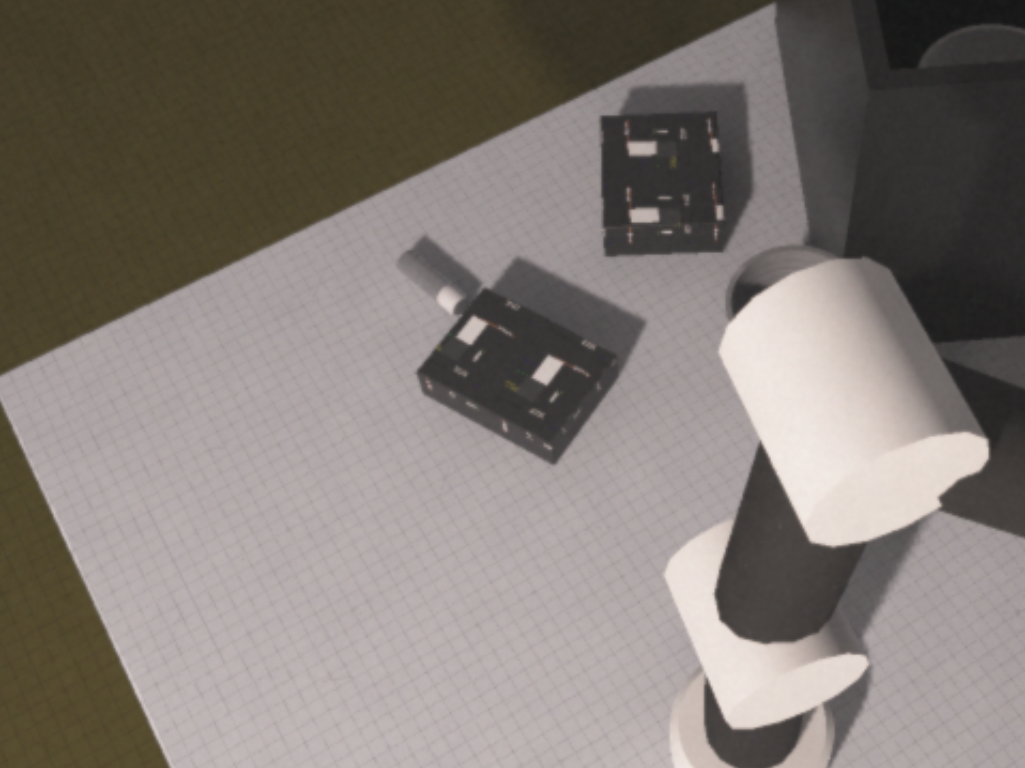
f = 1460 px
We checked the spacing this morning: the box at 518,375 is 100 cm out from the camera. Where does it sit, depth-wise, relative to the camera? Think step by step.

Depth ≈ 100.0 cm (your figure)
So the depth is 100.0 cm.
